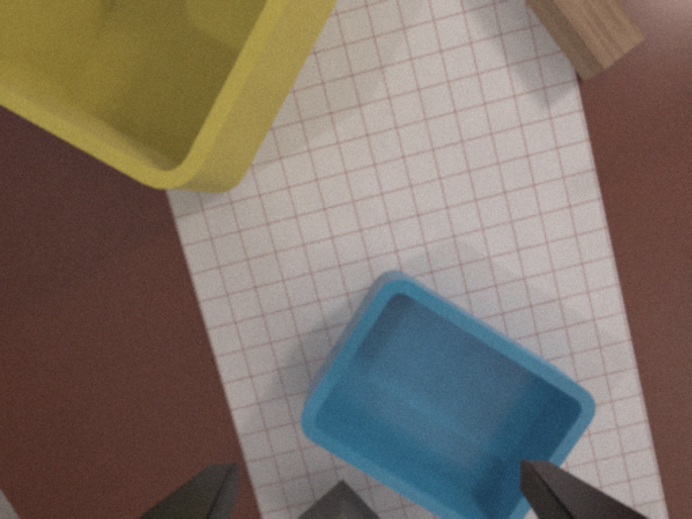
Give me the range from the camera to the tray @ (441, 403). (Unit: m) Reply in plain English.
The camera sees the tray @ (441, 403) at a depth of 0.286 m.
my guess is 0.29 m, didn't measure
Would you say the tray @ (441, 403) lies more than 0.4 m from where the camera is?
No.
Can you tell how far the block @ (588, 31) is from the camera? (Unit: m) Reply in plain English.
The camera sees the block @ (588, 31) at a depth of 0.246 m.
